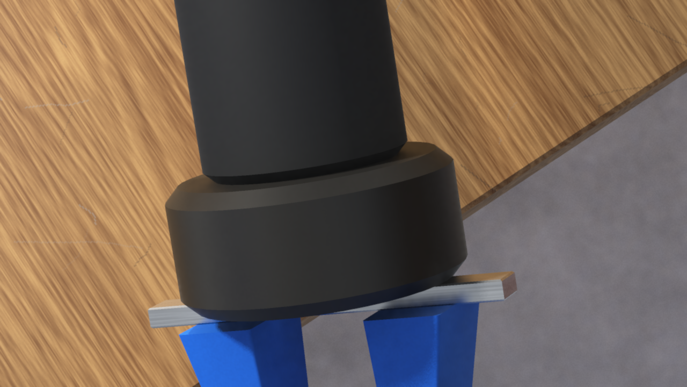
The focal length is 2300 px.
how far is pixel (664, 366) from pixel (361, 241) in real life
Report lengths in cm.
108.3 cm

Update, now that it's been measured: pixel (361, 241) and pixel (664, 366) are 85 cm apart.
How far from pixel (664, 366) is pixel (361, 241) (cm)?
85 cm

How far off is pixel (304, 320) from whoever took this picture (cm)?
74.2 cm

